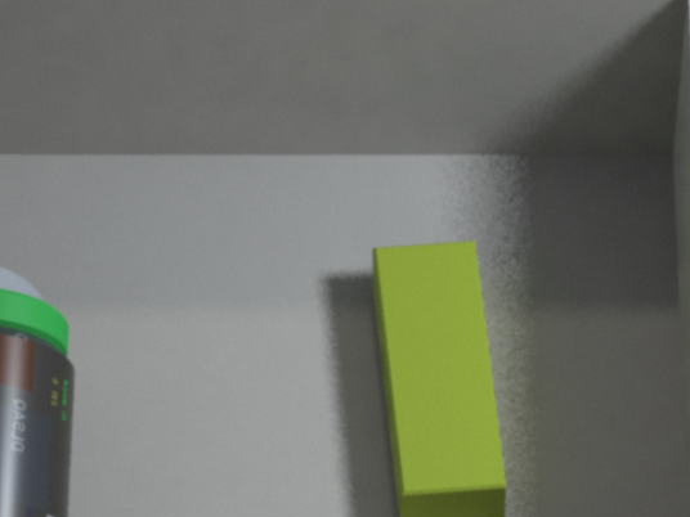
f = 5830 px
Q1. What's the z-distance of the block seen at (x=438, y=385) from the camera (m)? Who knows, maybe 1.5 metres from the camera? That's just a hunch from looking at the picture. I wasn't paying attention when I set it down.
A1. It's roughly 2.31 metres from the lens.

